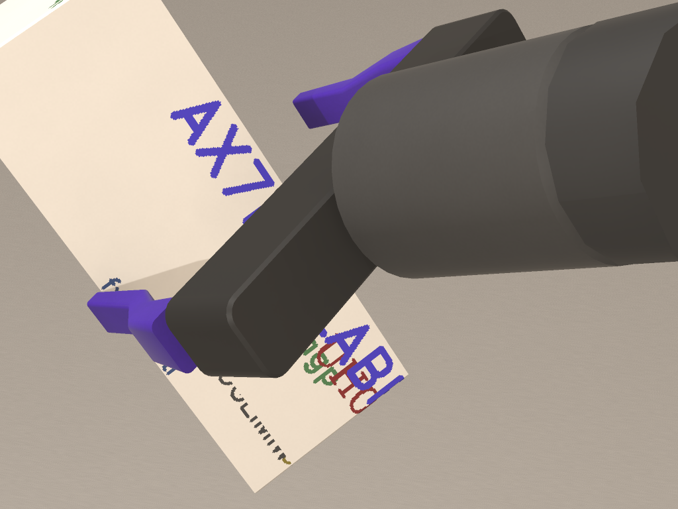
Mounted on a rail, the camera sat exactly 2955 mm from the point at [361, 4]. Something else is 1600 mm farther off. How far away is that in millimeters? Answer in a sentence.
That comes to 4555 mm.

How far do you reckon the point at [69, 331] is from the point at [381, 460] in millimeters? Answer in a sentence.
The point at [69, 331] and the point at [381, 460] are 573 mm apart.

